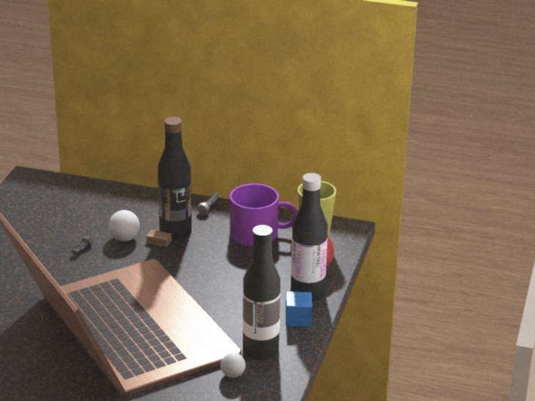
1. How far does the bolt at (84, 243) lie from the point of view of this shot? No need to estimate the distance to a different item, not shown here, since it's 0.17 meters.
2.59 meters
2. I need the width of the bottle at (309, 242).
0.06 meters
